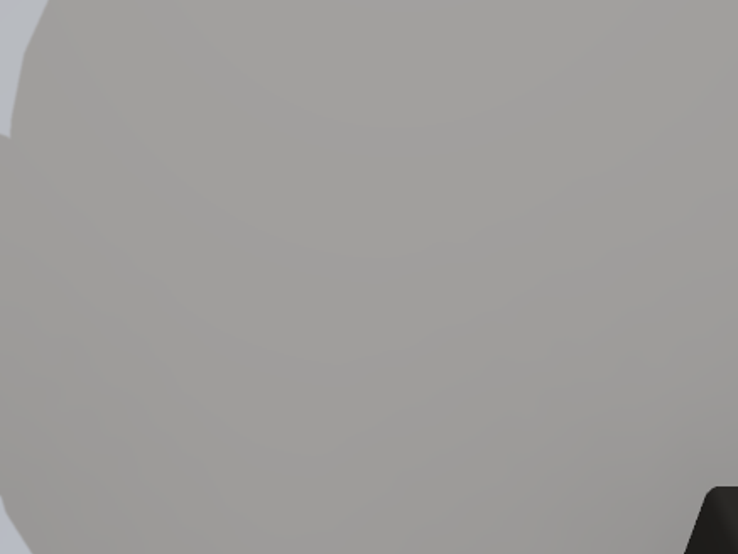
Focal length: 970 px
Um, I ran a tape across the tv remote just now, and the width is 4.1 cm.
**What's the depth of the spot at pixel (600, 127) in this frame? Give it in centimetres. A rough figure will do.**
11 cm.

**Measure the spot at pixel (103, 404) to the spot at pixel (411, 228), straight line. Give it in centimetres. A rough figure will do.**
4 cm.

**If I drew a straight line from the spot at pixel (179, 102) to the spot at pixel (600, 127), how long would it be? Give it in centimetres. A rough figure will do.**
5 cm.

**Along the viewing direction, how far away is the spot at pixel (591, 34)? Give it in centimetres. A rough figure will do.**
11 cm.

